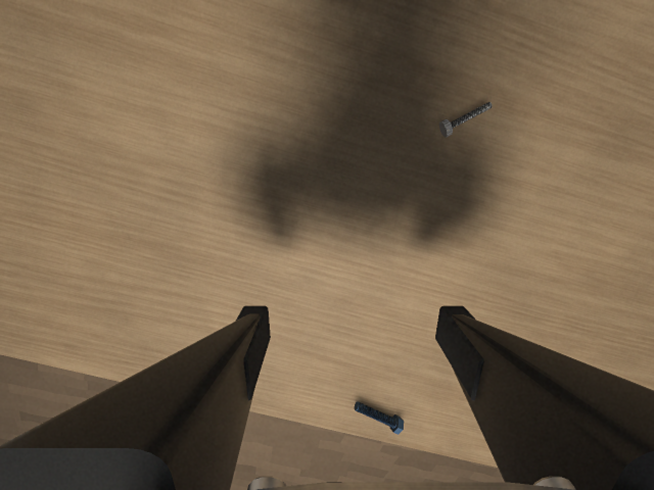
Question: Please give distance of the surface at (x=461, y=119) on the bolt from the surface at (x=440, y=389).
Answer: 16.2 cm

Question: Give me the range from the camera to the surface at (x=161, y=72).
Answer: 11.6 cm

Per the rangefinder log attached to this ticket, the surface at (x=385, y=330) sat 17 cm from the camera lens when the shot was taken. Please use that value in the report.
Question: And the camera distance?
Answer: 17 cm

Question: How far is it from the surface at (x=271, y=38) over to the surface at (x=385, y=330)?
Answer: 17 cm

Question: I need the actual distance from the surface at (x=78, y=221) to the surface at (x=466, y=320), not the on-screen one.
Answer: 20.4 cm

